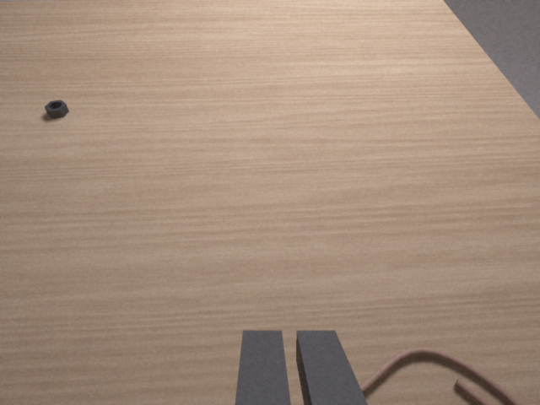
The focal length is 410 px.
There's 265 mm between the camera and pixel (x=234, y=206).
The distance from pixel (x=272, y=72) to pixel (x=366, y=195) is 164 mm.
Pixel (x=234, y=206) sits 265 mm from the camera.
